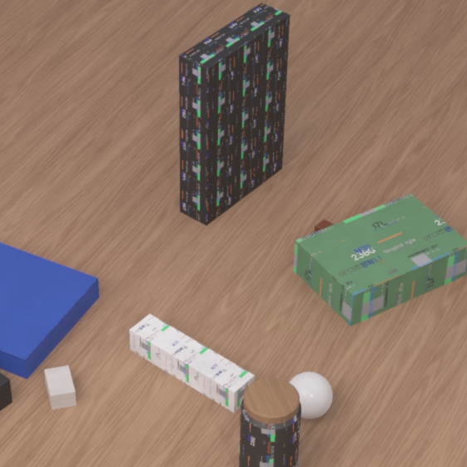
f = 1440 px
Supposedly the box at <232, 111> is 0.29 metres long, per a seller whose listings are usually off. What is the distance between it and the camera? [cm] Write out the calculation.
Physical span: about 31.5 cm
Edges: (225, 211), (235, 19)
Span in the image = sqrt((235 - 225)^2 + (211 - 19)^2) = 192 px
Depth = focal length * physical span / span in the image = 1440 * 31.5 / 192 = 236.2 cm
